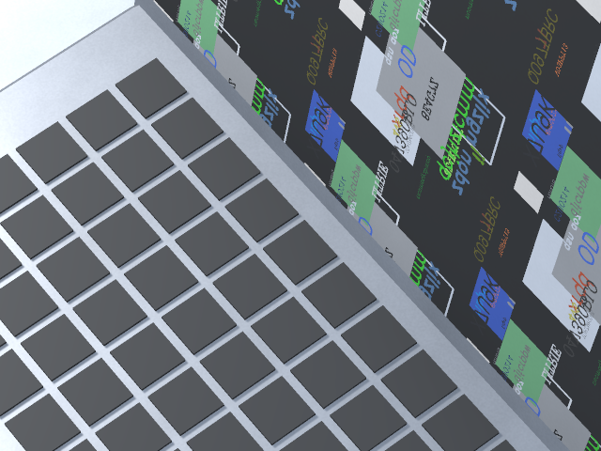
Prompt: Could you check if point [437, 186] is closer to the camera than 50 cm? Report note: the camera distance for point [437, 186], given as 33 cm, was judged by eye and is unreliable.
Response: No.

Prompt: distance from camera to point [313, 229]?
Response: 88 cm.

